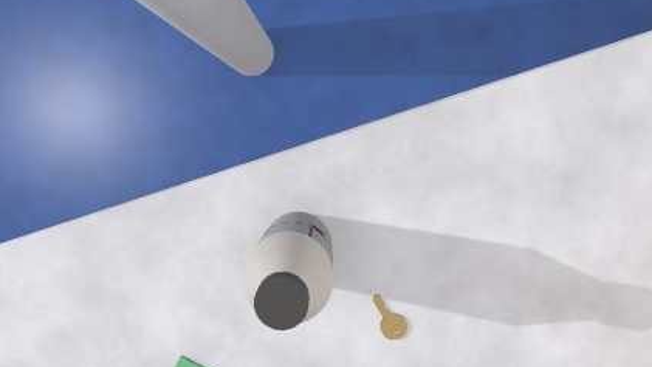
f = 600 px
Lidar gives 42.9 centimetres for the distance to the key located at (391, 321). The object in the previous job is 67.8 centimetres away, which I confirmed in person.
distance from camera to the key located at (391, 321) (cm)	42.9
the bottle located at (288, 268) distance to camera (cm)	29.7
